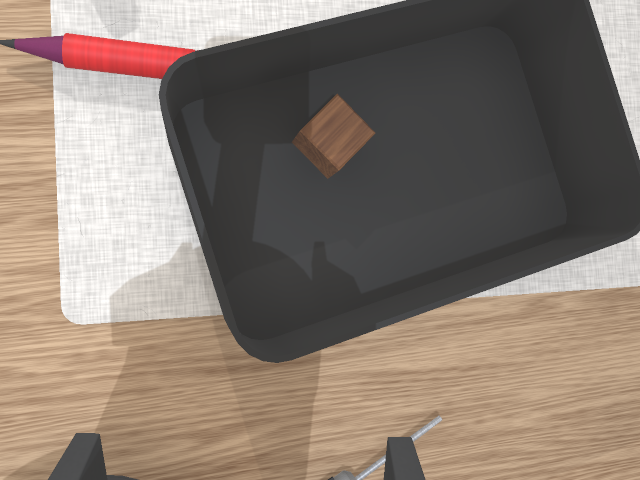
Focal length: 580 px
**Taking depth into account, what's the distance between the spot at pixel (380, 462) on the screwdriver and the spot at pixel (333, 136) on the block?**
186 mm.

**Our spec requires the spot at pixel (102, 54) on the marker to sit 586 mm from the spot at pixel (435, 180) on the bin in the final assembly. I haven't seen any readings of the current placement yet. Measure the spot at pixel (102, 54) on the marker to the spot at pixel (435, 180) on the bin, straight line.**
203 mm.

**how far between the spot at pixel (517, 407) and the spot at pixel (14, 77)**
351 mm.

